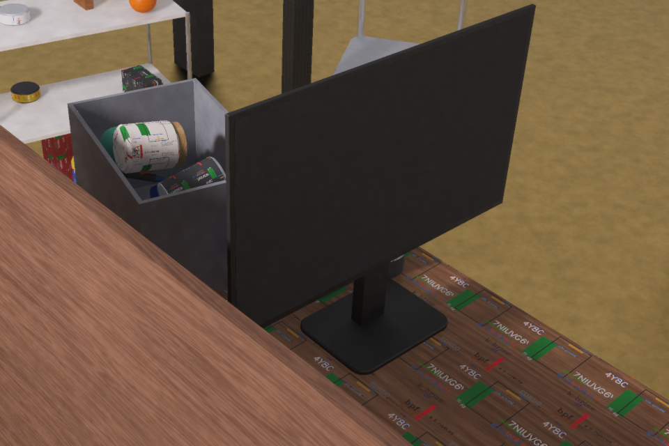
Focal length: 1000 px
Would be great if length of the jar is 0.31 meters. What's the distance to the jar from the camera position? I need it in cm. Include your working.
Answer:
Physical size ≈ 13.1 cm
Endpoints: (114, 150), (186, 141)
Size in pixels = √((186 - 114)² + (150 - 141)²) = 73 px
Depth = focal length · physical size / size in pixels = 1000 · 13.1 / 73 = 179.5 cm
